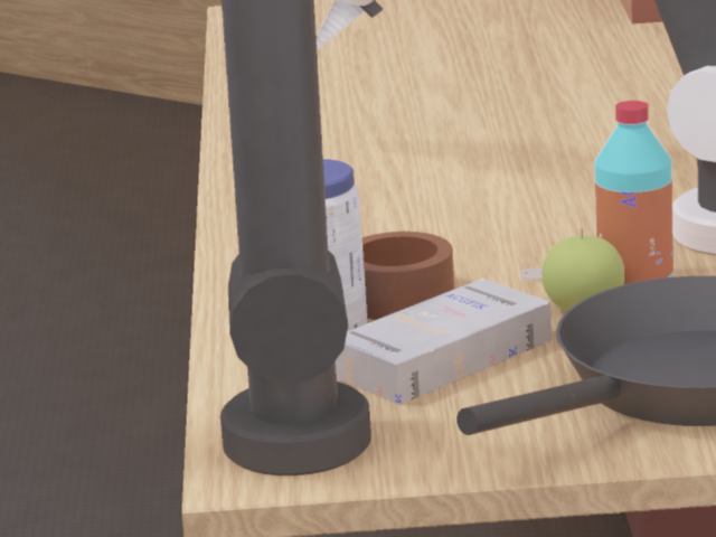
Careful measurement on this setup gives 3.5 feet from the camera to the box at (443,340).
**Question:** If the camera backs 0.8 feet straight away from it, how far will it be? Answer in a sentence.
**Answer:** Going by the figure you gave, it's 4.3 feet.

